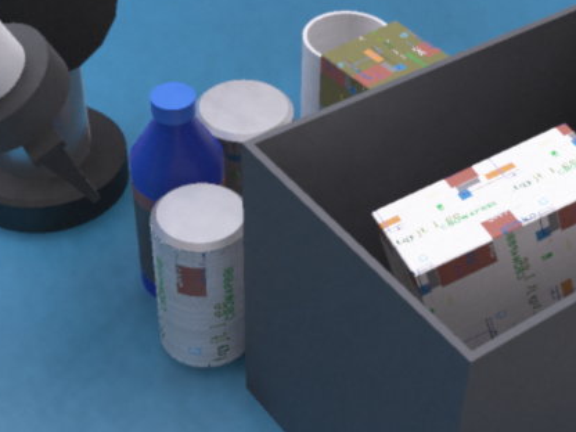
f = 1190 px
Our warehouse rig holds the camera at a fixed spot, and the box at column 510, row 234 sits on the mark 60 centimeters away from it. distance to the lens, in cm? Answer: You said it's 60 centimetres.
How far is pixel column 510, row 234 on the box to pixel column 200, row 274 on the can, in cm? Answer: Straight line: 20.3 centimetres.
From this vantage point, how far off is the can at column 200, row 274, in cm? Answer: The camera is 71.5 centimetres from the can at column 200, row 274.
